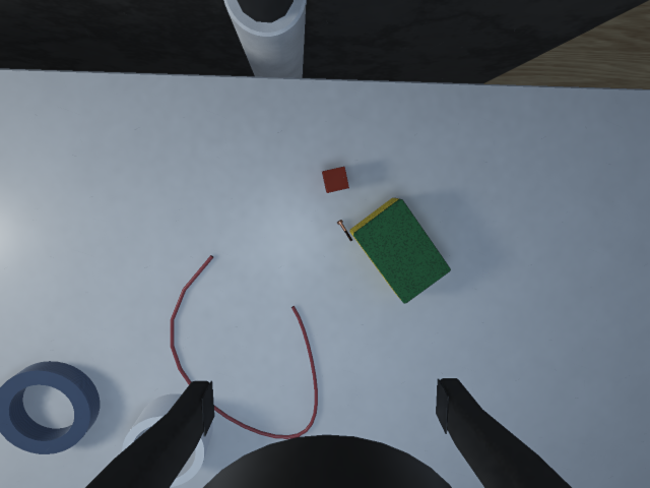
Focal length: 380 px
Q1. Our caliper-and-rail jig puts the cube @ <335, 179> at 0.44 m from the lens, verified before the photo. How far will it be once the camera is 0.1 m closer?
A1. 0.34 m

